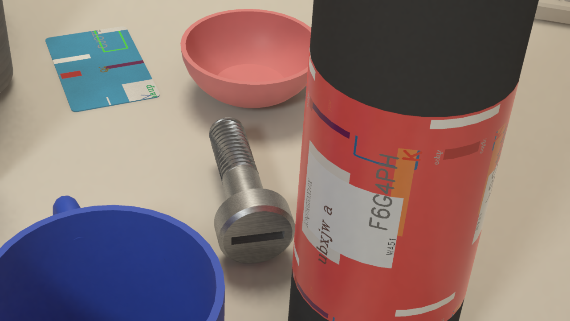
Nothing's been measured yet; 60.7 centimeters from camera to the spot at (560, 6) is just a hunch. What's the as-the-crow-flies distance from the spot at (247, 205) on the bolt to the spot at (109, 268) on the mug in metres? About 0.083 m apart.
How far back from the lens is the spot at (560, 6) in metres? That's 0.656 m.
